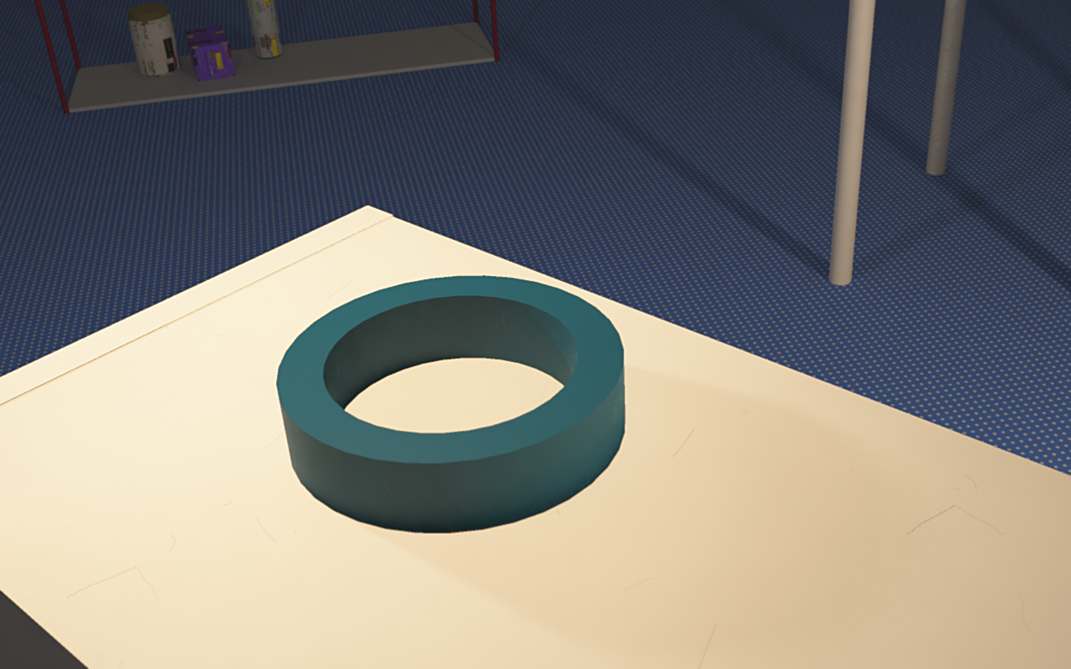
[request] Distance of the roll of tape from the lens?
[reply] 33 cm.
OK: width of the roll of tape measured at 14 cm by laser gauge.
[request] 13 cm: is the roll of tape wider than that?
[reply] Yes.
